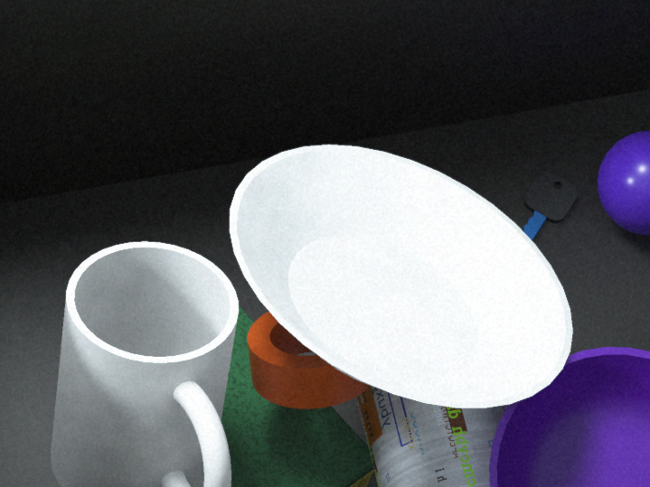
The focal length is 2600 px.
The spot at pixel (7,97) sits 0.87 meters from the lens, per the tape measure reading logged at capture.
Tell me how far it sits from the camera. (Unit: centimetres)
87cm, as you mentioned.

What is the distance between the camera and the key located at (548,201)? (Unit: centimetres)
That's 96.4cm.

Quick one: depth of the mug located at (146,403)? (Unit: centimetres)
77.8cm.

